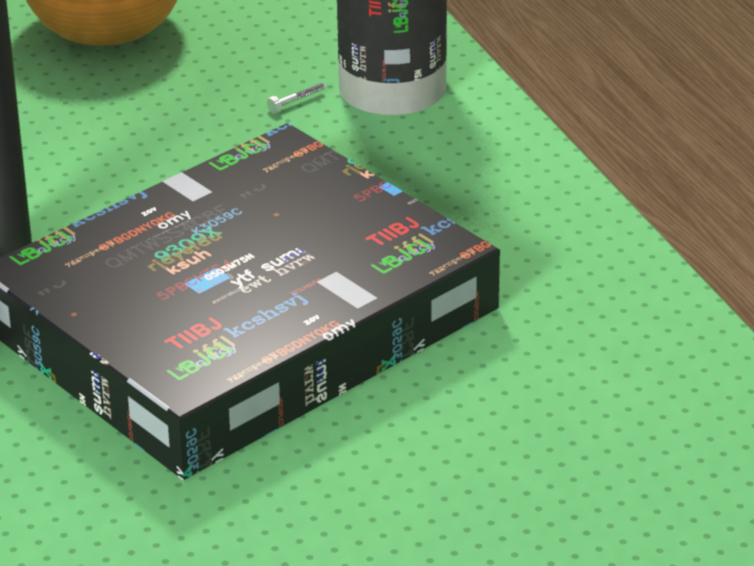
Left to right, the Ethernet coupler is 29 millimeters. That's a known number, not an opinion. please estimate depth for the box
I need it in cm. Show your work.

Real span ≈ 15.1 cm
Edges: (59, 385), (408, 195)
Apparent span = √((408 - 59)² + (385 - 195)²) = 397 px
Focal length ≈ 2640 px
Depth = focal length × real span / apparent span = 2640 × 15.1 / 397 = 100.4 cm
